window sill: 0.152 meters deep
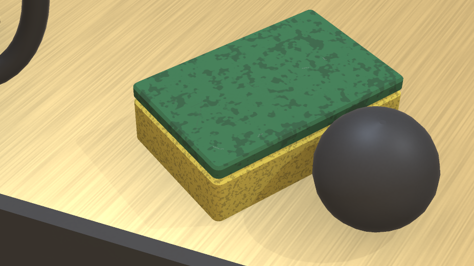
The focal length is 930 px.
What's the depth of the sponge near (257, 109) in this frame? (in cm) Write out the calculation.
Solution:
Actual size ~ 9.0 cm
Endpoints: (159, 161), (370, 52)
Apparent size = sqrt((370 - 159)**2 + (161 - 52)**2) = 237 px
Depth = focal length * actual size / apparent size = 930 * 9.0 / 237 = 35.3 cm
